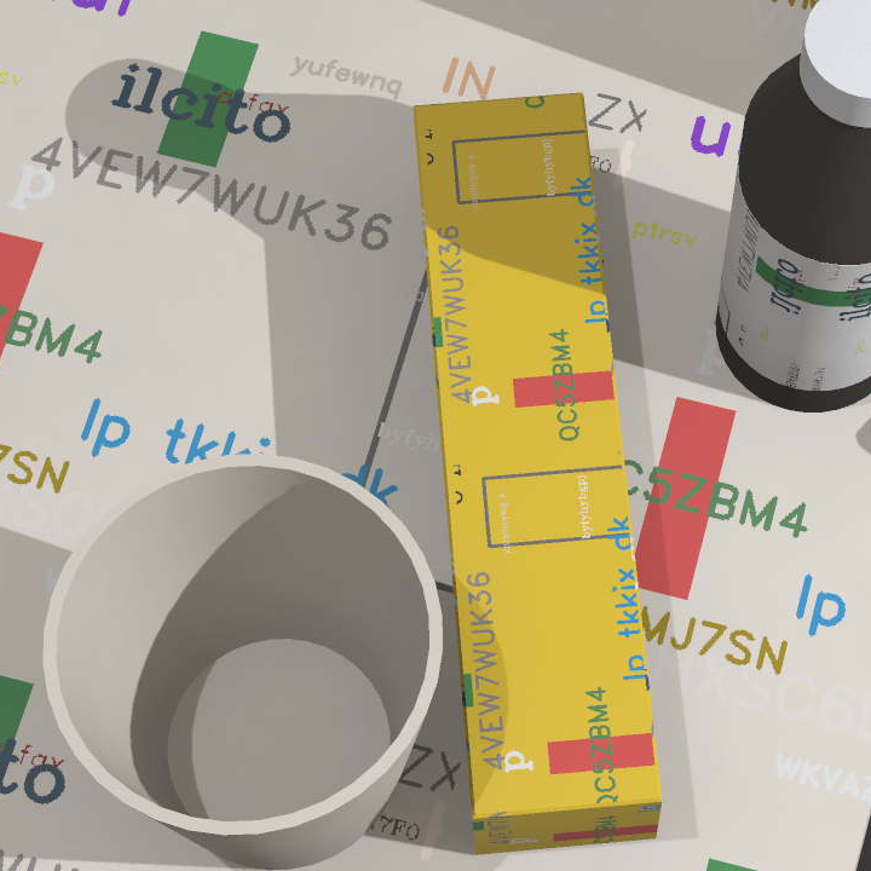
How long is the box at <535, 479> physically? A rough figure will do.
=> 20cm.
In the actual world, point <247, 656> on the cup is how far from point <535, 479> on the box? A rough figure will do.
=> 9cm.
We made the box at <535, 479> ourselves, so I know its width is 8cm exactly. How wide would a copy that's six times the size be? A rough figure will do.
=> 48cm.
